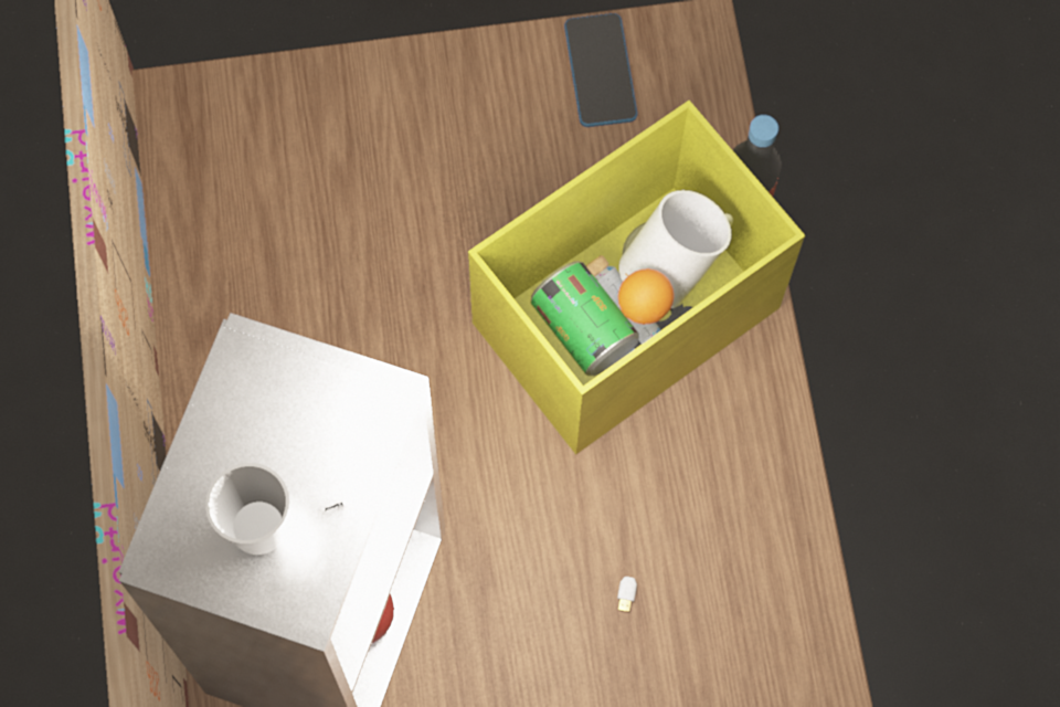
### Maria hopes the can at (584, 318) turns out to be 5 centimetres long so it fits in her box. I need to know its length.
around 12 centimetres

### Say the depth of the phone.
around 254 centimetres

